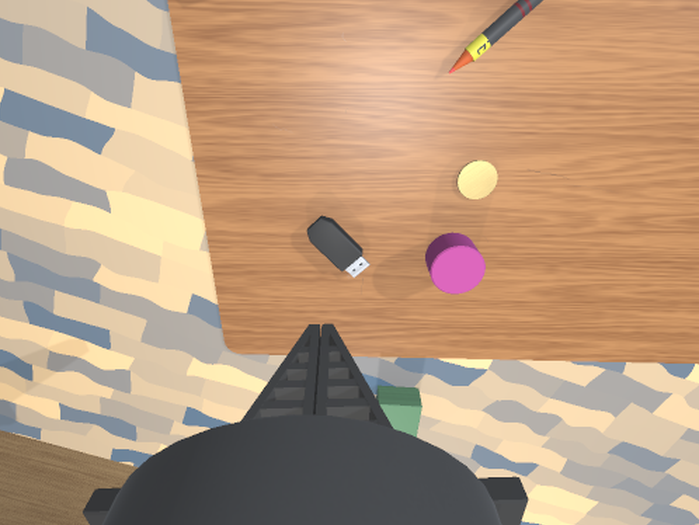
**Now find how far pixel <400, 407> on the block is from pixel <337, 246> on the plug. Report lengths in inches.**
5.3 inches

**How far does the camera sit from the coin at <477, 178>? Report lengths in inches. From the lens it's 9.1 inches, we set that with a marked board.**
9.1 inches

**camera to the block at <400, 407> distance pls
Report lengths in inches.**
11.4 inches

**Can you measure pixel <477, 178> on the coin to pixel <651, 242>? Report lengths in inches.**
4.8 inches

